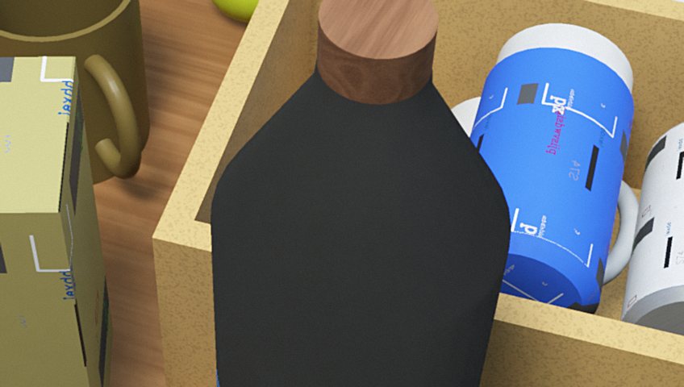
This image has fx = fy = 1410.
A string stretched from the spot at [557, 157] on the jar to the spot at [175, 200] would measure 15.3 centimetres.
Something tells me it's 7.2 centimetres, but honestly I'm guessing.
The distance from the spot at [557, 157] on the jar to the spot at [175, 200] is 15.3 centimetres.
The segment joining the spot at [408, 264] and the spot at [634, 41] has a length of 31.6 centimetres.
